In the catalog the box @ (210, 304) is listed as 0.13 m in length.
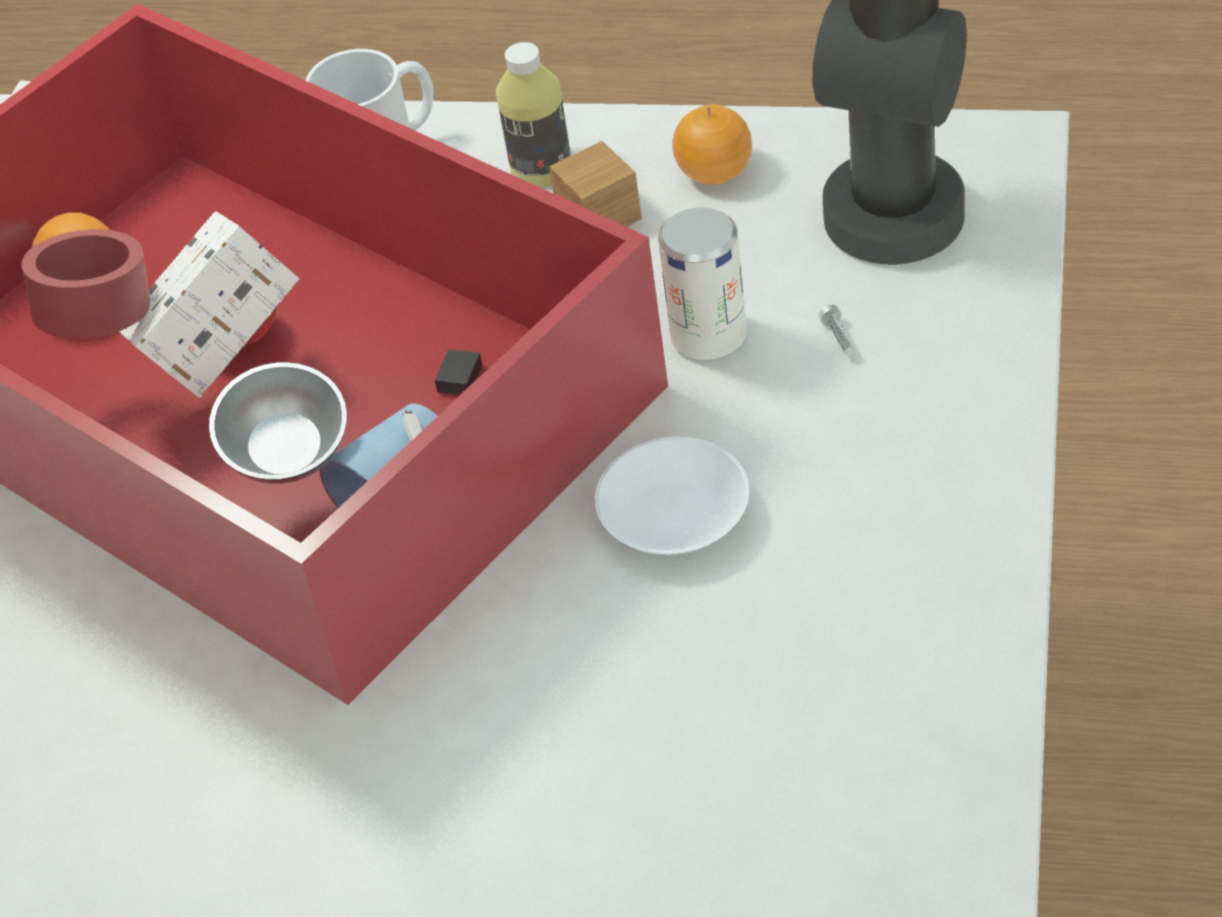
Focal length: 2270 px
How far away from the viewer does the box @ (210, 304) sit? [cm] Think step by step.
Real span ≈ 13.0 cm (from the question)
Edge pixels: (158, 363), (258, 243)
Span in pixels = sqrt((258 - 158)^2 + (363 - 243)^2) = 156 px
Distance from the camera = focal length * real span / span in pixels = 2270 * 13.0 / 156 = 189.2 cm
